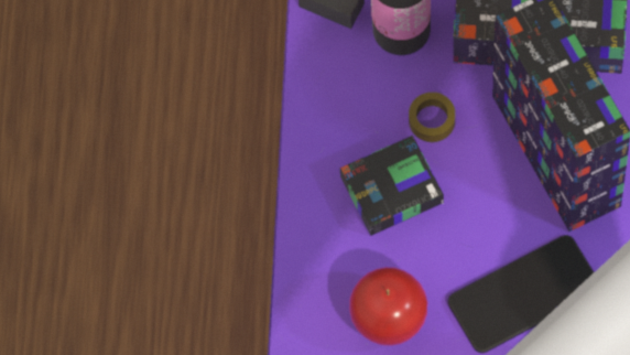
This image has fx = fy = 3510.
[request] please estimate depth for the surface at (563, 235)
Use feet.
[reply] Approximately 11.6 feet.
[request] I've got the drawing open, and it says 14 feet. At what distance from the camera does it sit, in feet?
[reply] The camera is 14 feet from the surface at (563, 235).
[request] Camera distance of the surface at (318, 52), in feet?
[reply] 14.4 feet.
